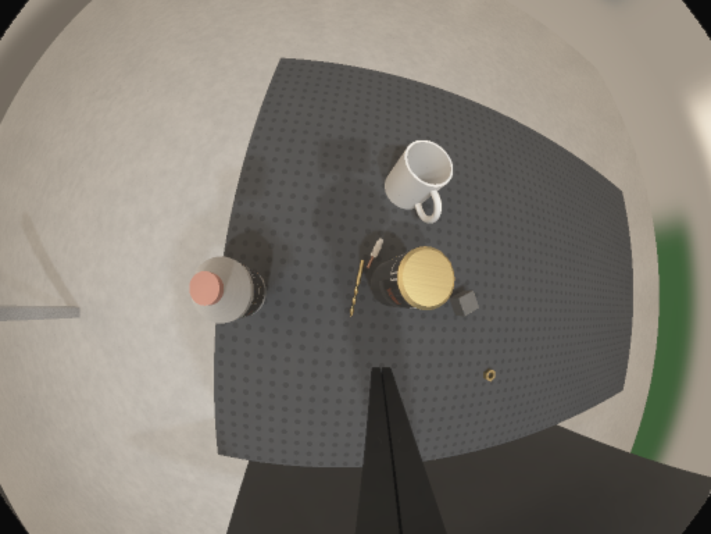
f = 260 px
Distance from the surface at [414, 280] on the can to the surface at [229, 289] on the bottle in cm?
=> about 17.8 cm
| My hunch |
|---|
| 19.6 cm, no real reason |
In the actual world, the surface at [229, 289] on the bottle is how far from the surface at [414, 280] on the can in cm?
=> about 17.8 cm
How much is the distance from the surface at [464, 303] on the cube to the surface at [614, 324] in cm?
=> about 62.7 cm
